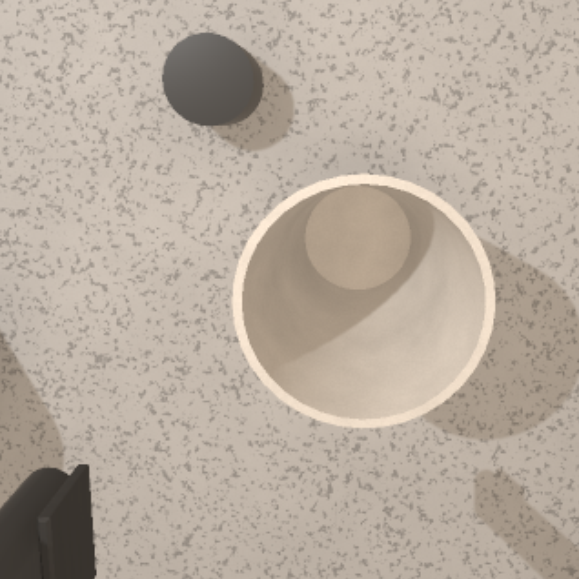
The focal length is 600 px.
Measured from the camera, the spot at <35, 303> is 31.6 cm away.
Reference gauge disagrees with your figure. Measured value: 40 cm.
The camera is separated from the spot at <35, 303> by 40 cm.
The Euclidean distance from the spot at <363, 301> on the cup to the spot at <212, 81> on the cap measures 15.1 cm.
